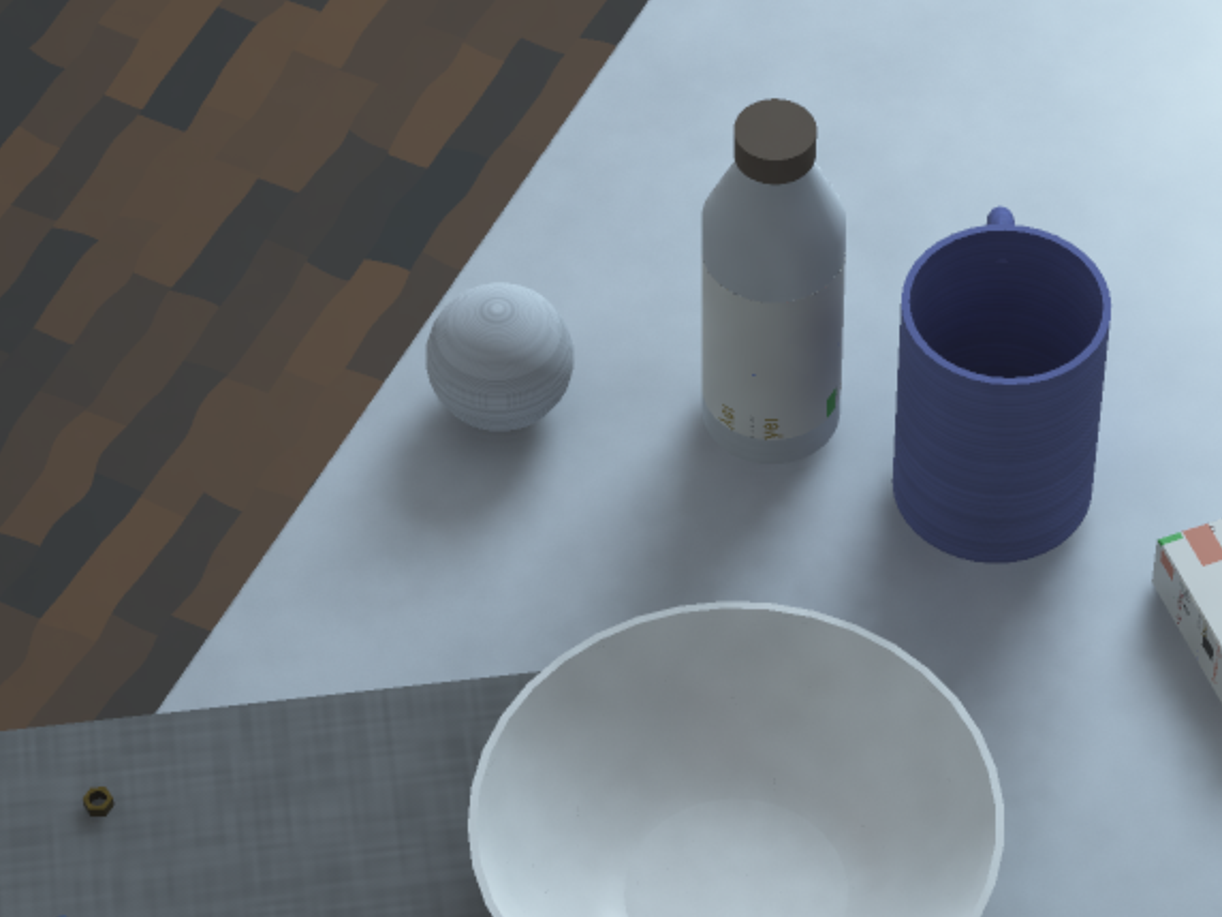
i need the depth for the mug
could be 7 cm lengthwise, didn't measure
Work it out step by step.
Physical size ≈ 13.1 cm
Edge pixels: (980, 562), (1014, 221)
Size in pixels = √((1014 - 980)² + (562 - 221)²) = 343 px
Focal length ≈ 4580 px
Distance = focal length · physical size / size in pixels = 4580 · 13.1 / 343 = 174.9 cm
